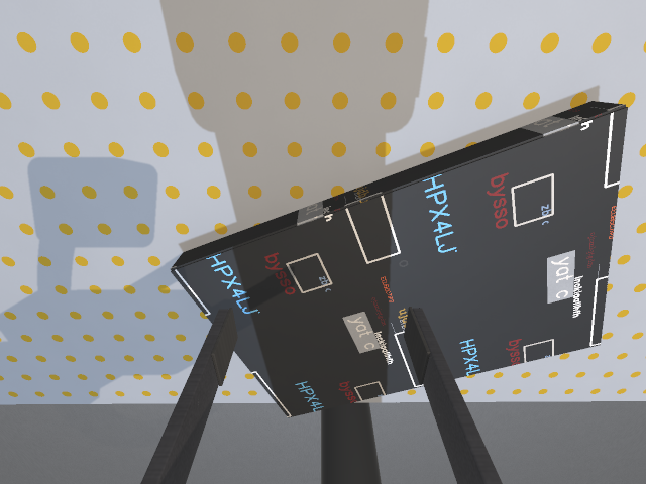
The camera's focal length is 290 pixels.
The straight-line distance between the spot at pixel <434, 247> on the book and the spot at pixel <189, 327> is 174 millimetres.
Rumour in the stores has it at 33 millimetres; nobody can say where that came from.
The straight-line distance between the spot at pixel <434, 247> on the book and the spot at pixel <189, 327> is 174 millimetres.
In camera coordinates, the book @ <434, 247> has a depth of 156 millimetres.
